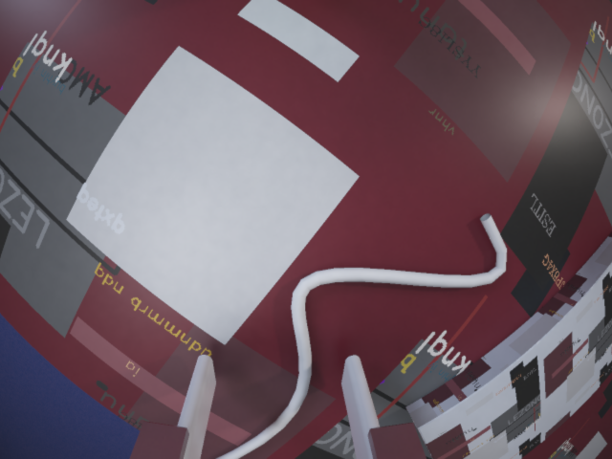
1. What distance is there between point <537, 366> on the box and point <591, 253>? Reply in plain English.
0.095 m
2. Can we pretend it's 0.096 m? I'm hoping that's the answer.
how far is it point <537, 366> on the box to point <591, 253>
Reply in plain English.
0.095 m
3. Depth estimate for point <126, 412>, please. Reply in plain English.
It's roughly 0.148 m from the lens.
